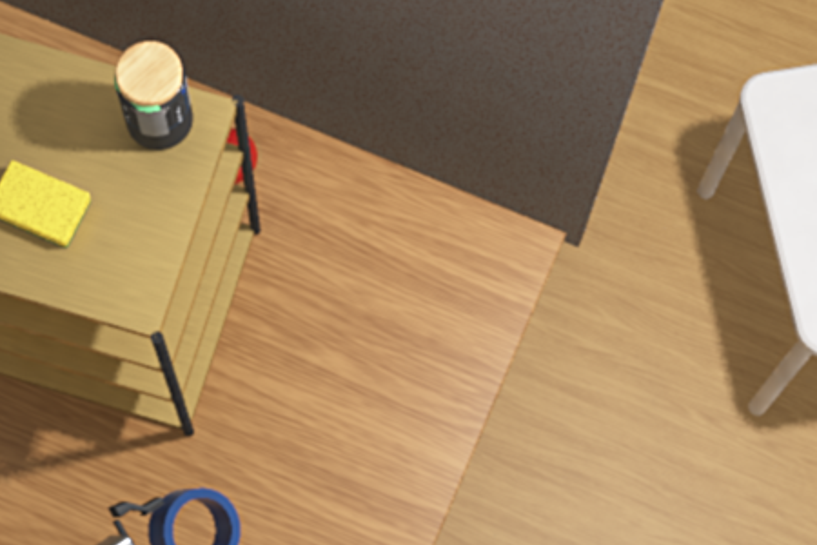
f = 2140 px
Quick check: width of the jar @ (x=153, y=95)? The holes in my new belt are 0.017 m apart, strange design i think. 0.08 m
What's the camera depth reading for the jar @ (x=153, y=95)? 2.33 m
